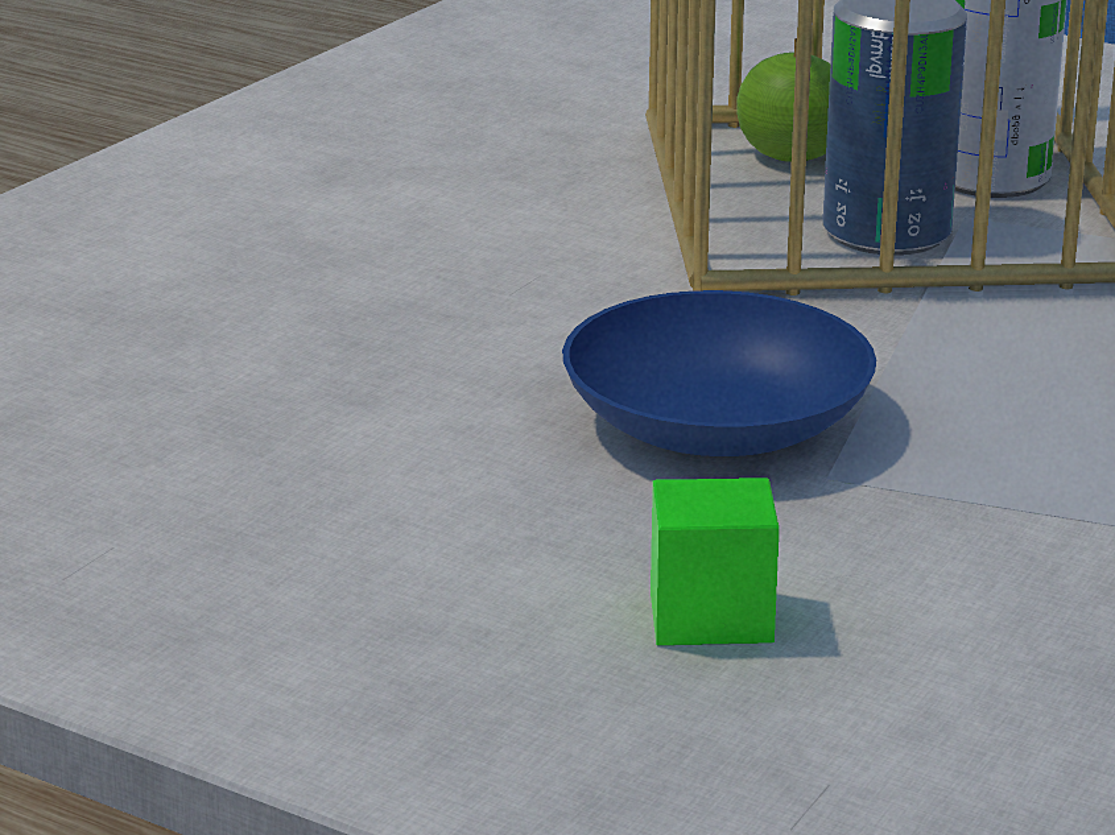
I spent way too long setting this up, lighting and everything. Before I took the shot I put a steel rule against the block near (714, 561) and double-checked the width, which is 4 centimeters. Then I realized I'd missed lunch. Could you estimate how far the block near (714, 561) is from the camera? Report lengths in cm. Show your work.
Actual span ~ 4.0 cm, as given
Edge pixels: (650, 562), (777, 560)
Span in pixels = sqrt((777 - 650)**2 + (562 - 560)**2) = 127 px
Focal length ~ 2470 px
Distance from the camera = focal length * actual span / span in pixels = 2470 * 4.0 / 127 = 77.8 cm
